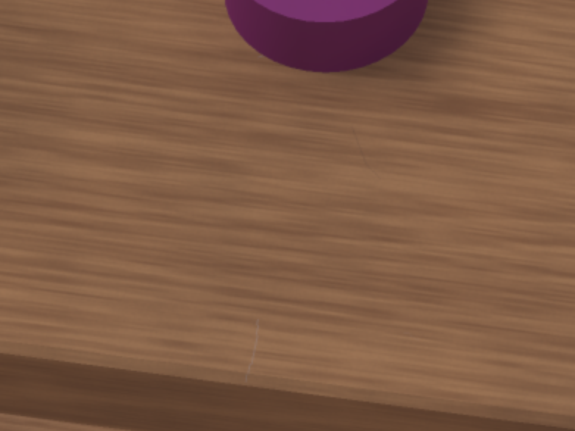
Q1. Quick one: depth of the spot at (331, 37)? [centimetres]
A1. ~79.3 centimeters.

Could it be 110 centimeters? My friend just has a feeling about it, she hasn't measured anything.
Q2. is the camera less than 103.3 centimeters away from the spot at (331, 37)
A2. Yes.

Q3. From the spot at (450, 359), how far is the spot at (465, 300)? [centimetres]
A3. ~1.6 centimeters.

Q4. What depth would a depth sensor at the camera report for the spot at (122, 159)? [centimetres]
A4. ~79.2 centimeters.

